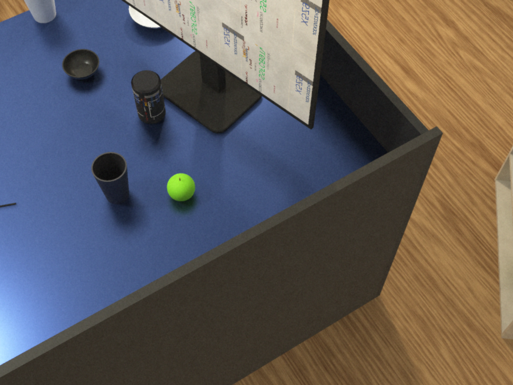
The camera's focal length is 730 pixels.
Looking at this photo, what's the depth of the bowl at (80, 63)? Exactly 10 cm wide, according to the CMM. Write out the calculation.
Physical size ≈ 10.0 cm (from the question)
Endpoints: (69, 75), (93, 52)
Apparent size = √((93 − 69)² + (75 − 52)²) = 33 px
Depth = focal length × physical size / apparent size = 730 × 10.0 / 33 = 221.2 cm
